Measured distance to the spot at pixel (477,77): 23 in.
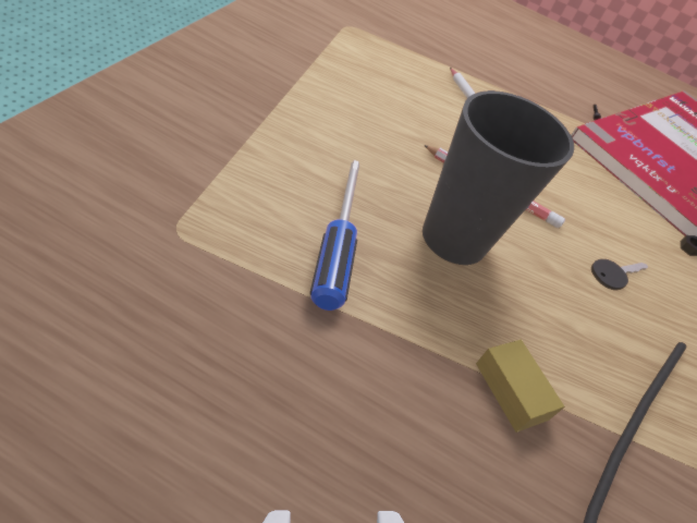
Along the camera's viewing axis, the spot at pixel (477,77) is 23 in out.
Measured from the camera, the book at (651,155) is 21 in away.
